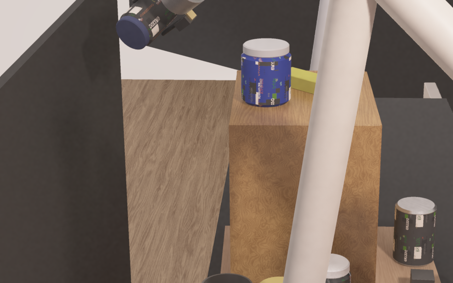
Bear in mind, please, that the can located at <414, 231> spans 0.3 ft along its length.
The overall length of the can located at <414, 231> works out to 0.3 ft.
